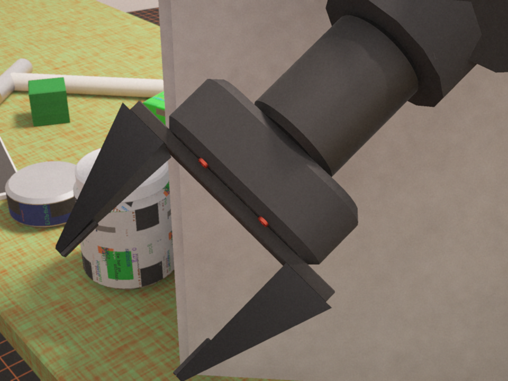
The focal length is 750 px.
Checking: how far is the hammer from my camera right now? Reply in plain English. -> 103 centimetres or so.
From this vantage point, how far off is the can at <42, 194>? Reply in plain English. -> Roughly 74.3 centimetres.
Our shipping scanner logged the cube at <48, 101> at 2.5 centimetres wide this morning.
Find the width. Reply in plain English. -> 2.5 centimetres
